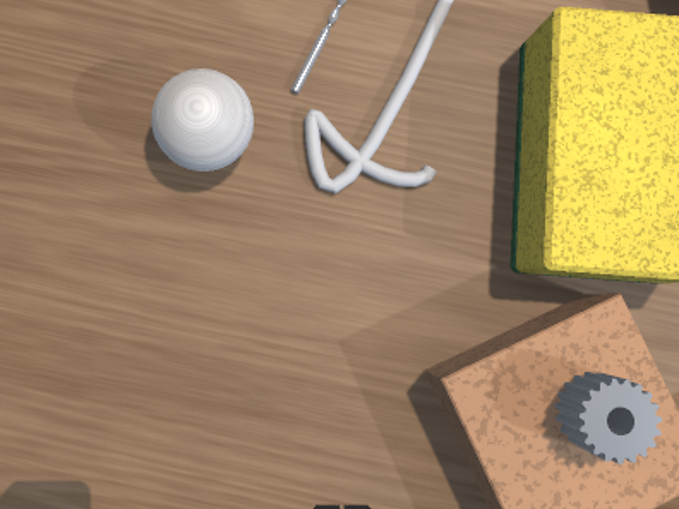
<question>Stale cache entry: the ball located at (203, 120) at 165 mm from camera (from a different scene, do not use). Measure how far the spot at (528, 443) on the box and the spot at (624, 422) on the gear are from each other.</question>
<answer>Roughly 34 mm.</answer>
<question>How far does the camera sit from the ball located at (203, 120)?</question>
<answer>Roughly 242 mm.</answer>
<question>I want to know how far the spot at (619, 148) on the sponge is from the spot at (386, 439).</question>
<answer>Roughly 145 mm.</answer>
